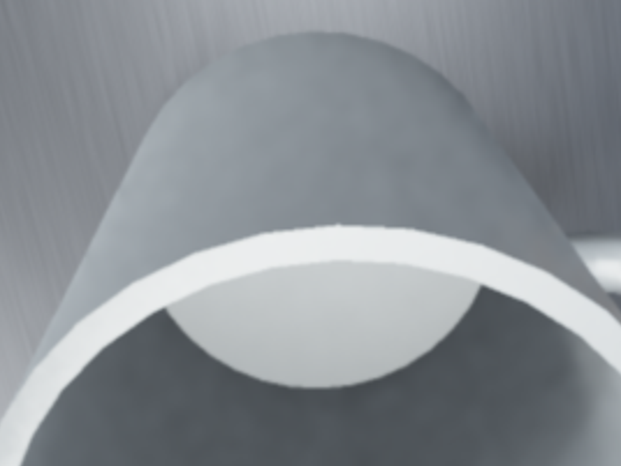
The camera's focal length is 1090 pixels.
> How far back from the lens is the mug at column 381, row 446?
188 millimeters
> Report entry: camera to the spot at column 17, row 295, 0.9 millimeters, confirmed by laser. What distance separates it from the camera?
0.9 millimeters can't be right. It looks like about 209 millimeters.
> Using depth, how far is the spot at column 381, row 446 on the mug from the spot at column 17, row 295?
76 millimeters
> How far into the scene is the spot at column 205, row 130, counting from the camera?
140 millimeters
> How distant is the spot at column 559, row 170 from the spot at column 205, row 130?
86 millimeters
